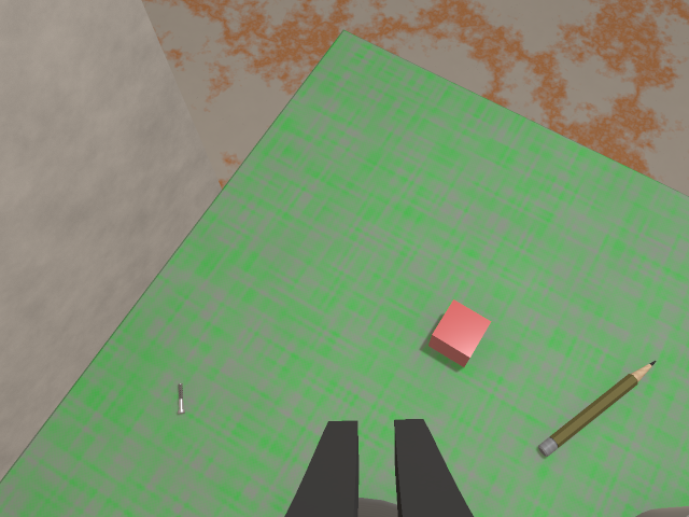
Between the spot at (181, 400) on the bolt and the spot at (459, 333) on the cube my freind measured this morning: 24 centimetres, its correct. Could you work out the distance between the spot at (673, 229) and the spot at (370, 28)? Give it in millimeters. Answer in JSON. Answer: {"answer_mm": 1510}
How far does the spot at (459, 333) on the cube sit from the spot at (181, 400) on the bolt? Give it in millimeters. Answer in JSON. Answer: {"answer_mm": 240}
